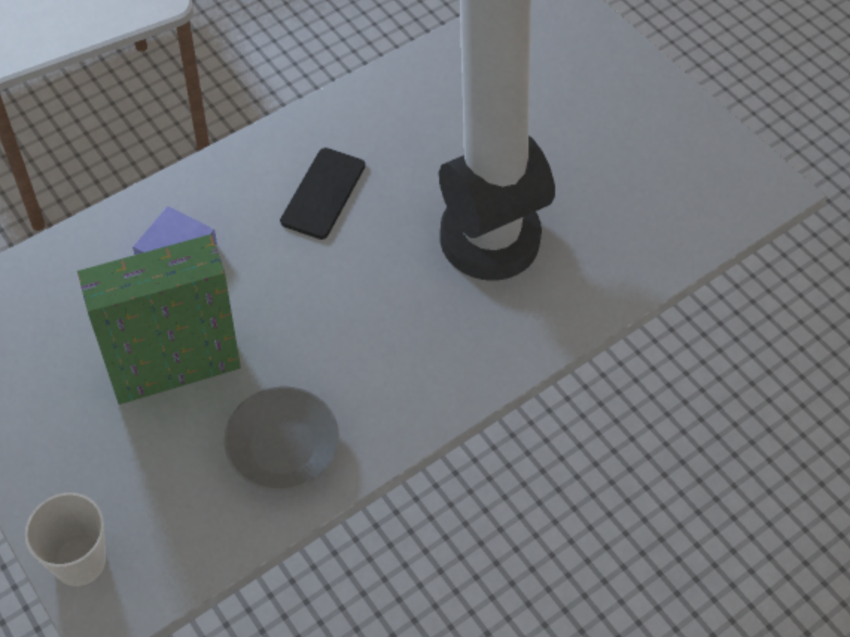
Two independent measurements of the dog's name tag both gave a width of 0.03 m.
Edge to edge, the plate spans 0.14 m.
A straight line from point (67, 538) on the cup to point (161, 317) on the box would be 0.28 m long.
